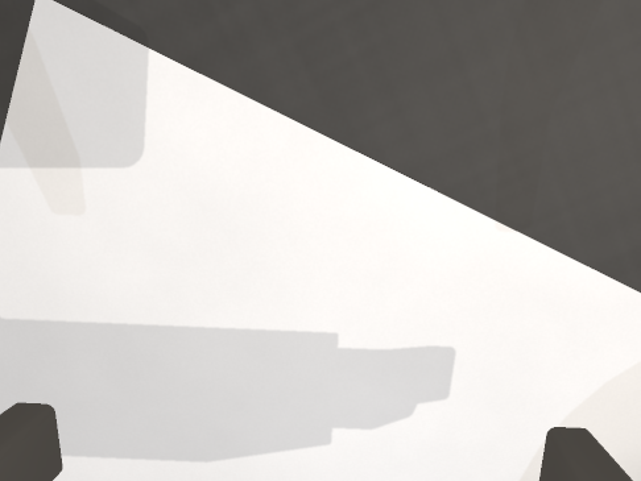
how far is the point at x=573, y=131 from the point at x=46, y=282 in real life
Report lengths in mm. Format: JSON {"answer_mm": 142}
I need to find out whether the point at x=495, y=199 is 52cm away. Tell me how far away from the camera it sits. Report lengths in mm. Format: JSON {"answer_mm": 113}
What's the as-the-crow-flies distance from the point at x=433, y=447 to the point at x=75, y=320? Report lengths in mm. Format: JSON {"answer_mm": 110}
